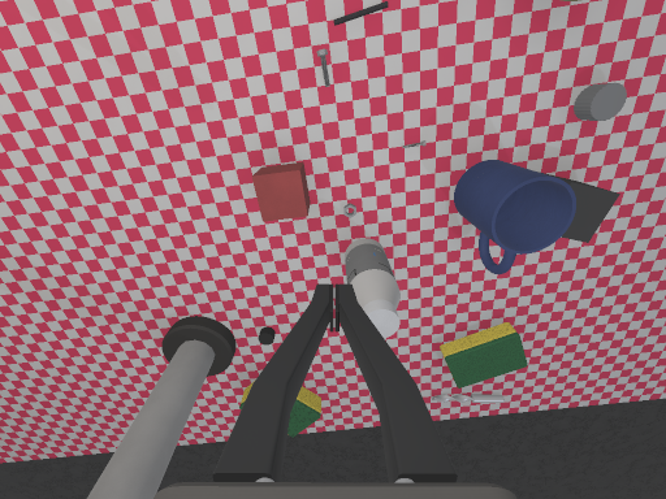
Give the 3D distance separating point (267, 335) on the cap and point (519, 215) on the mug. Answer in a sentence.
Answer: The vector from point (267, 335) on the cap to point (519, 215) on the mug has a length of 32 centimetres.
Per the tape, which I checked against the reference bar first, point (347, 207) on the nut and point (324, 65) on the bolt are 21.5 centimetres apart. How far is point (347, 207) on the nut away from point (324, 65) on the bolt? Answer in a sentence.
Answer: The vector from point (347, 207) on the nut to point (324, 65) on the bolt has a length of 21.5 centimetres.
